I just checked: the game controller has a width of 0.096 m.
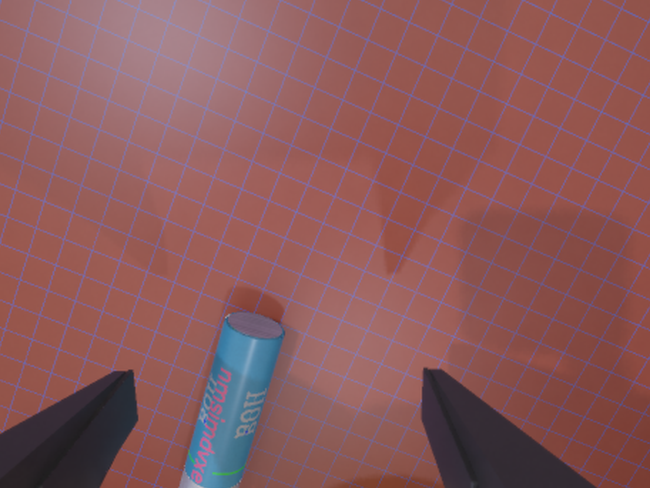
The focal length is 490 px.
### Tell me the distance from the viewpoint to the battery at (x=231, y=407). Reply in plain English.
The depth of the battery at (x=231, y=407) is 0.14 m.

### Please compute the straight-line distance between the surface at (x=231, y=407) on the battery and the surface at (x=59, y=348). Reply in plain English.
As the crow flies, the surface at (x=231, y=407) on the battery to the surface at (x=59, y=348) is 0.061 m.

